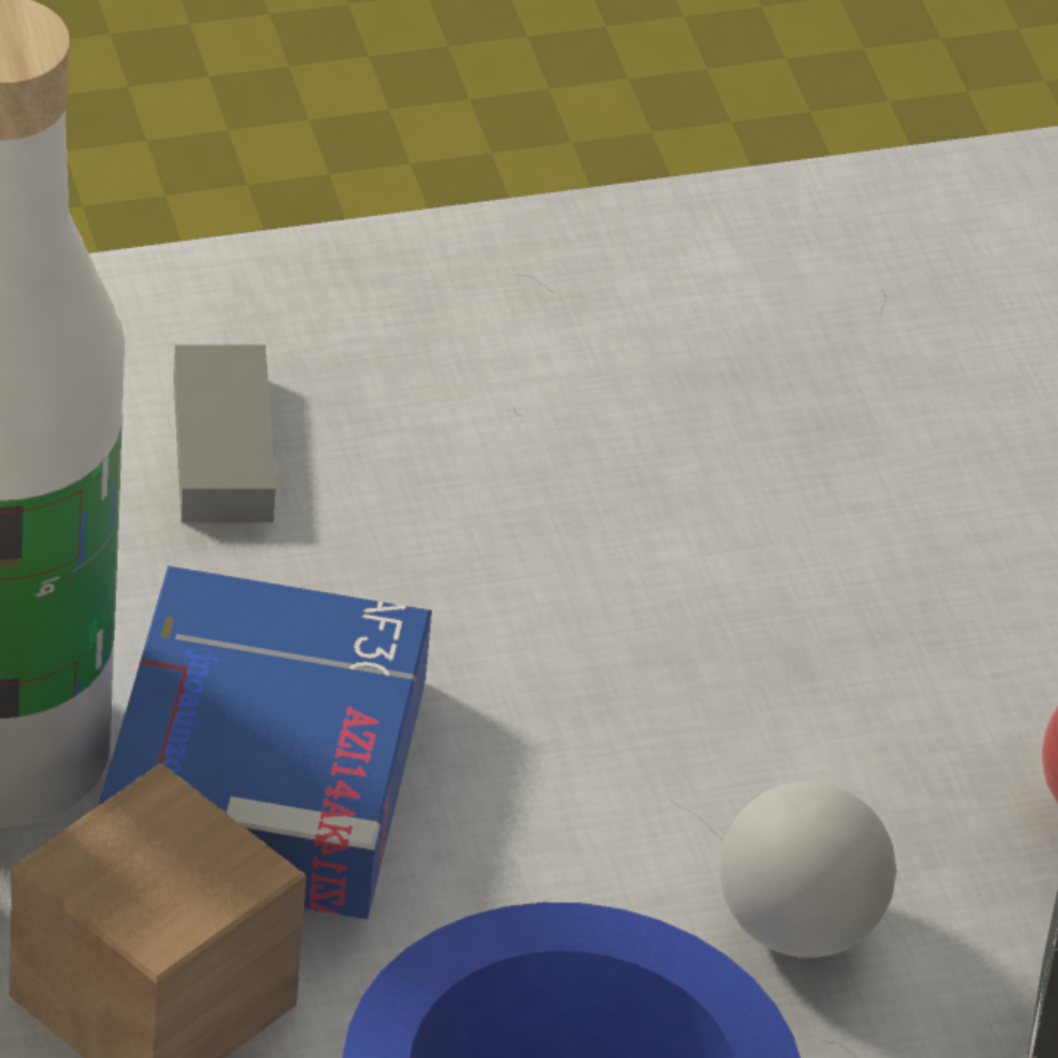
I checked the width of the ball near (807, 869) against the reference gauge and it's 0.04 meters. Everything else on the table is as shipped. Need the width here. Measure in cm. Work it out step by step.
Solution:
Physical size = 4.0 cm (your figure)
Answer: 4.0 cm
